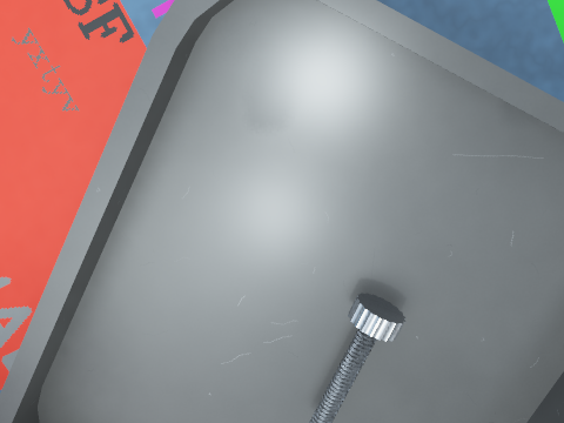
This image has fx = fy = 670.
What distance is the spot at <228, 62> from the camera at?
22.5 centimeters
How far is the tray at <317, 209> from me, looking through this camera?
23.9 centimeters
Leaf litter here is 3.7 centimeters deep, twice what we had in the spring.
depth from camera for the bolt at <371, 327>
23.1 centimeters
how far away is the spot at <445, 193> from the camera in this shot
23.4 centimeters
